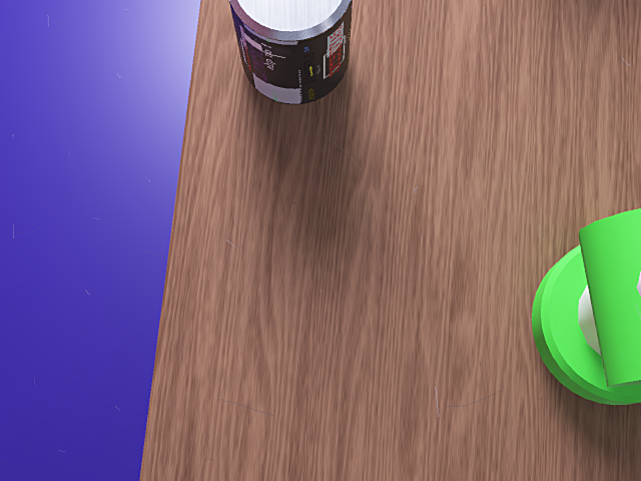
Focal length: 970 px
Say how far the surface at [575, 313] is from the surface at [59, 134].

909 millimetres

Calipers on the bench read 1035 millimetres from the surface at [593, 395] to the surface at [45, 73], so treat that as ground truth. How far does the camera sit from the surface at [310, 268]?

666 millimetres

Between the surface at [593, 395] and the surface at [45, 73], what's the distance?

1035 millimetres

